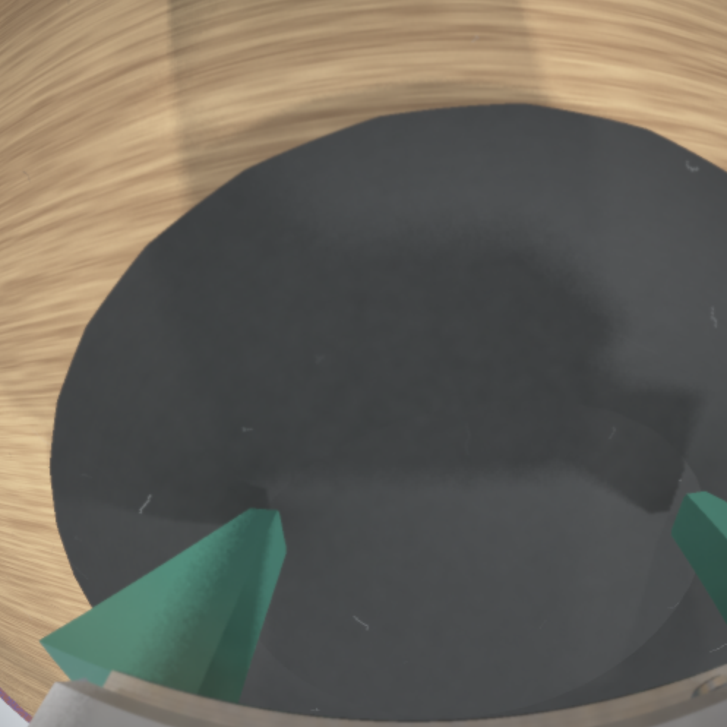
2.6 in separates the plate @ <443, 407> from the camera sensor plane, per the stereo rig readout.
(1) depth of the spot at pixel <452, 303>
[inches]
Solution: 2.2 in
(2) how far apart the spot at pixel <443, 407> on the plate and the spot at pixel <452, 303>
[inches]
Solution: 0.7 in
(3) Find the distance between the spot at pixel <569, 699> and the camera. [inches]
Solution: 3.7 in
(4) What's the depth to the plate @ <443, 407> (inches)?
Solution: 2.6 in
